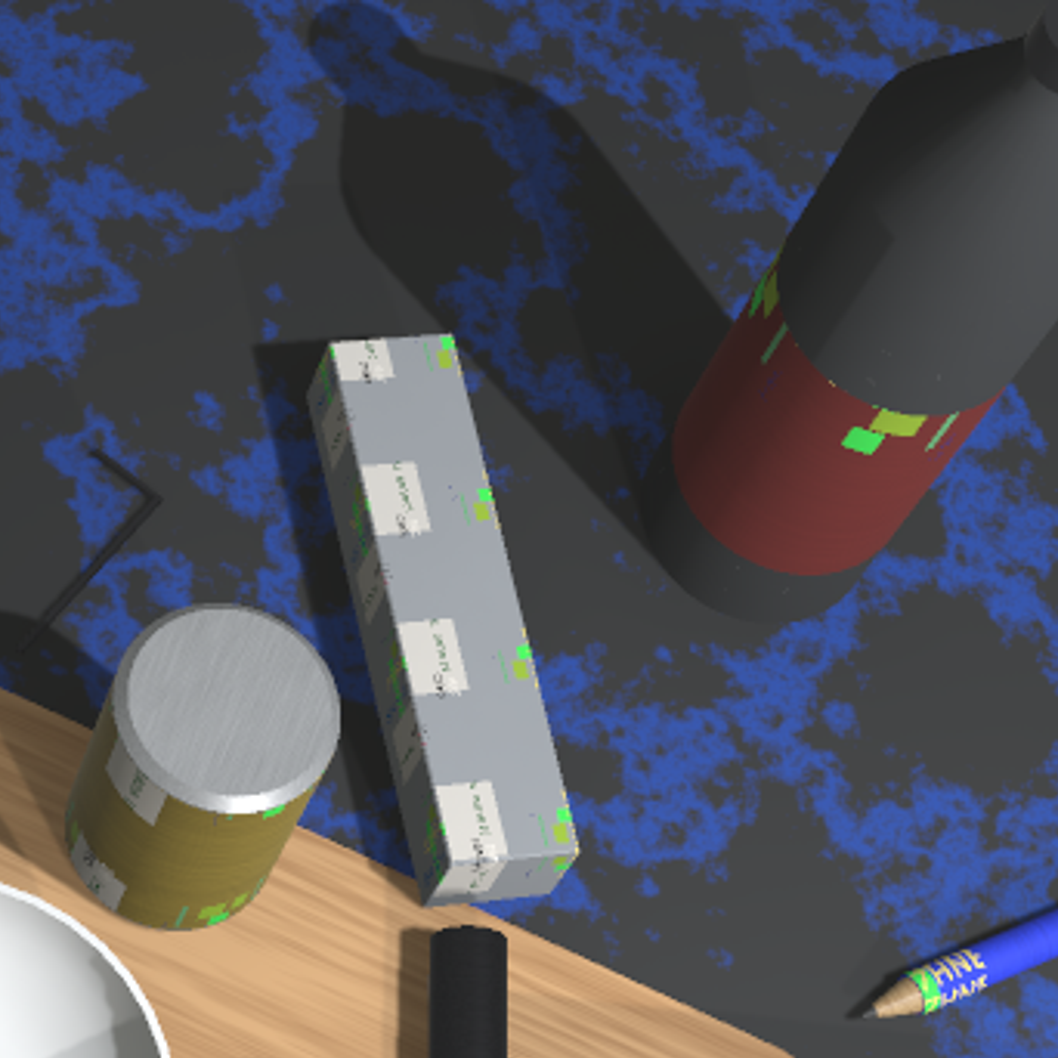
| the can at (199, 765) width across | 72 mm |
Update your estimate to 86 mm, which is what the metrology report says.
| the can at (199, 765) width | 86 mm |
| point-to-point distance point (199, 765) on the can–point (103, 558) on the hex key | 201 mm |
